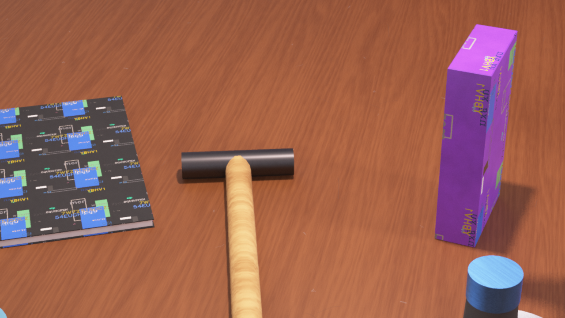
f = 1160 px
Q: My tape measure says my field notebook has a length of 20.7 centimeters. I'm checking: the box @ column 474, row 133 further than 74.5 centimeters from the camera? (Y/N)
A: Y
